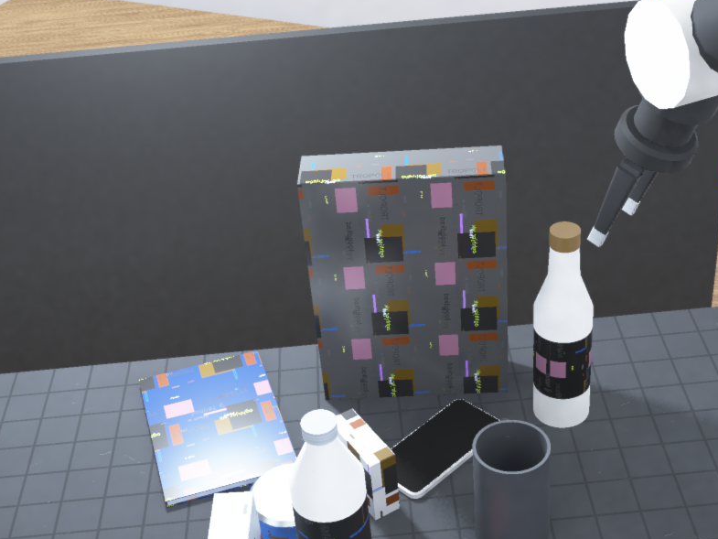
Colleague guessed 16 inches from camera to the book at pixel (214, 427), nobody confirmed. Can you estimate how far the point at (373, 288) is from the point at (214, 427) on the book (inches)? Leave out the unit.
9.3

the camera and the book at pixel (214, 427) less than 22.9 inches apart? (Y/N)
N.

